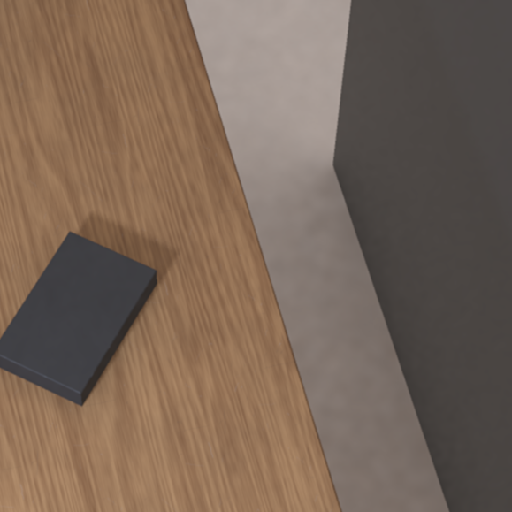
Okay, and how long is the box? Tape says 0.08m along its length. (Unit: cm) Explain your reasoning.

True size = 8.0 cm, as given
No estimate is needed, so the answer is 8.0 cm.
